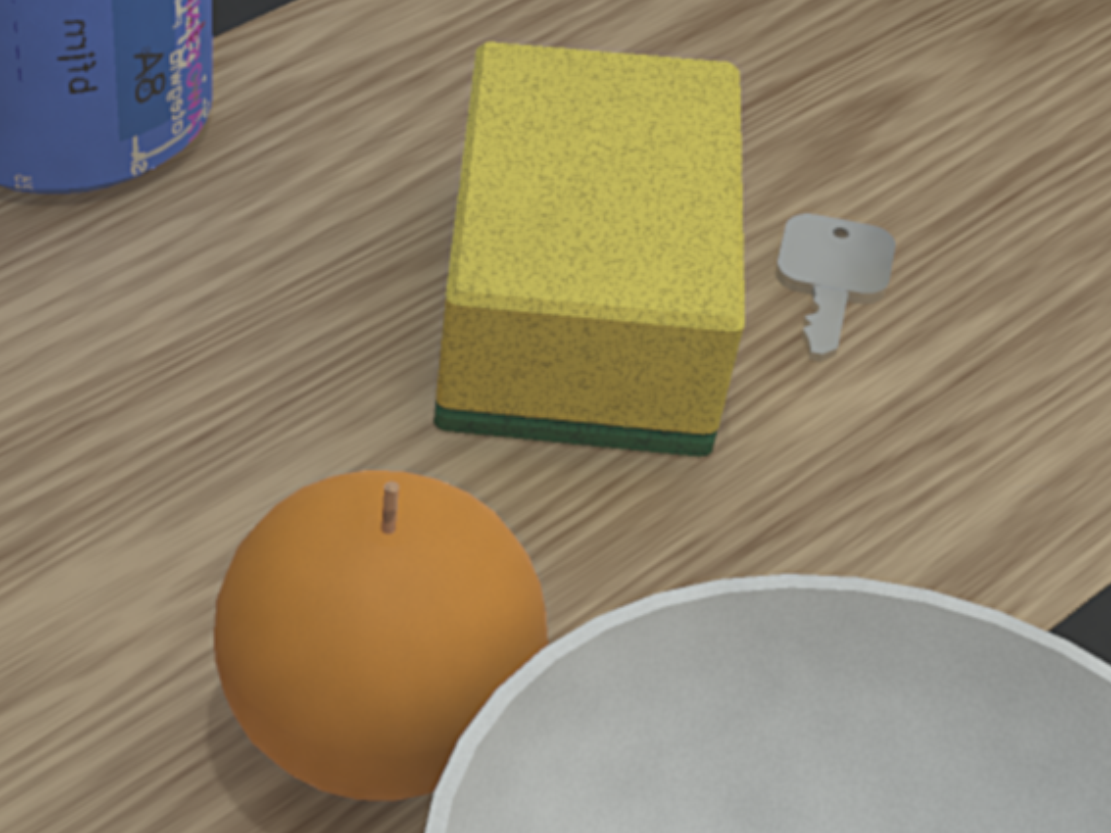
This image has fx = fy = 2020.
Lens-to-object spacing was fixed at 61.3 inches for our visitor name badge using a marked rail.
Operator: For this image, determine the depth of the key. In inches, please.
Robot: approx. 18.5 inches
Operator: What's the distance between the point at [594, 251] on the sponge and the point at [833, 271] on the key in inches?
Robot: approx. 3.2 inches
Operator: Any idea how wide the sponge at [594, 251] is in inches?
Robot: approx. 2.4 inches
